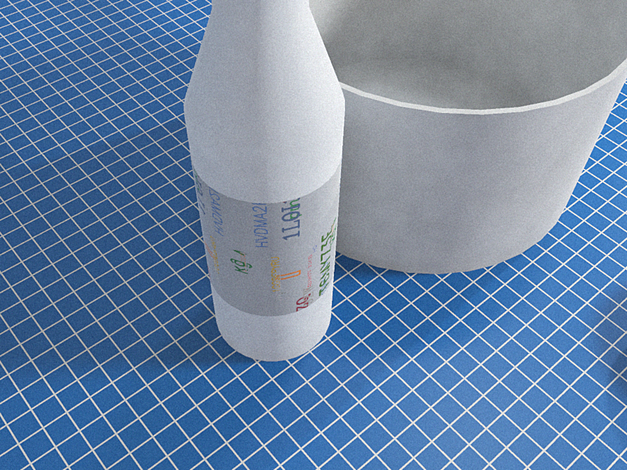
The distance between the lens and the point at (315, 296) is 0.321 m.
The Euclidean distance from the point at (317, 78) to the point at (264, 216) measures 0.057 m.
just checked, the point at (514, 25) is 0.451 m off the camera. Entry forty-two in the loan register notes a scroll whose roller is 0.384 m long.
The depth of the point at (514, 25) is 0.451 m.
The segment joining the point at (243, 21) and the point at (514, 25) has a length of 0.286 m.
